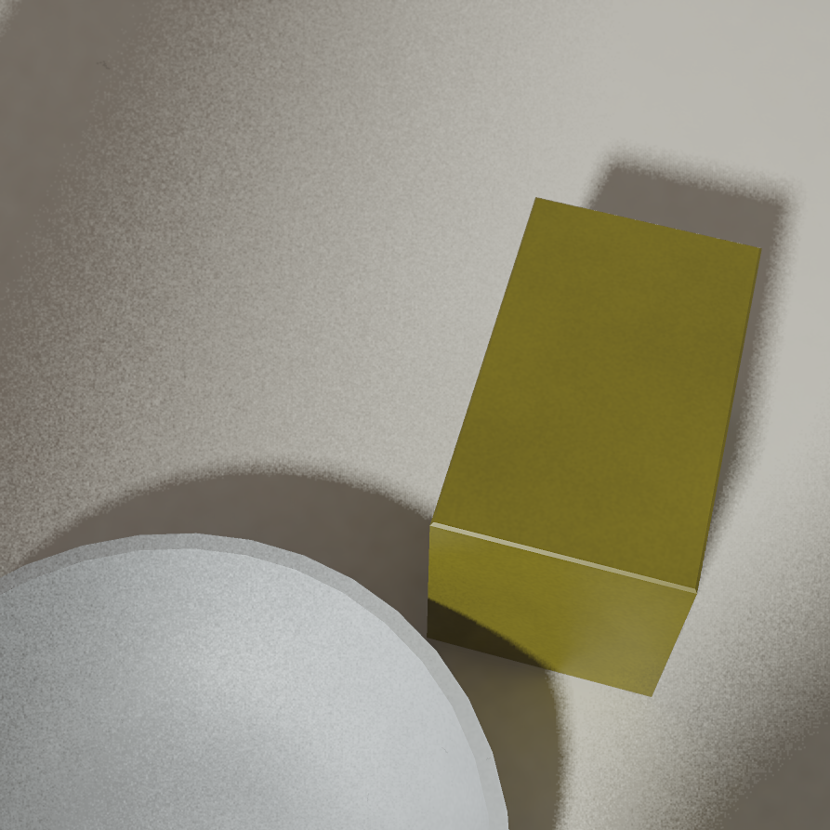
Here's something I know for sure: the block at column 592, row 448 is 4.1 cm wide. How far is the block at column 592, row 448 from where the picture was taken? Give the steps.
Physical size = 4.1 cm (your figure)
Endpoints: (468, 409), (718, 476)
Size in the image = √((718 - 468)² + (476 - 409)²) = 259 px
Focal length ≈ 1300 px
Depth = focal length × physical size / size in the image = 1300 × 4.1 / 259 = 20.6 cm
